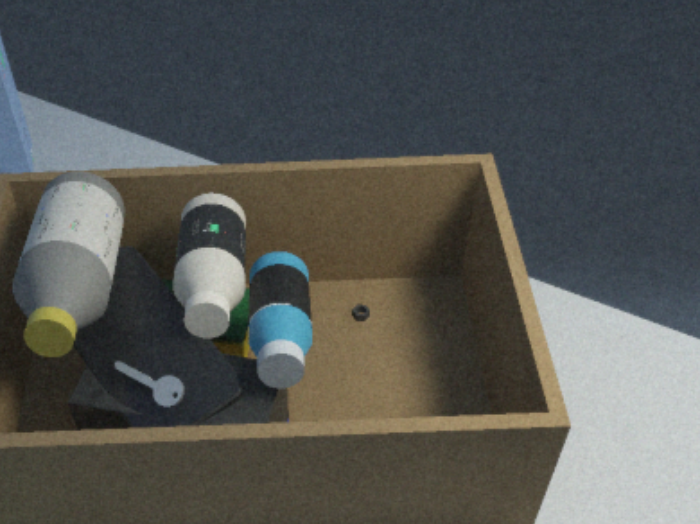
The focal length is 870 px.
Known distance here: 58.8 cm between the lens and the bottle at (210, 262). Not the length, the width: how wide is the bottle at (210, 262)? About 4.7 cm.
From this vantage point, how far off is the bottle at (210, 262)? 58.8 cm.
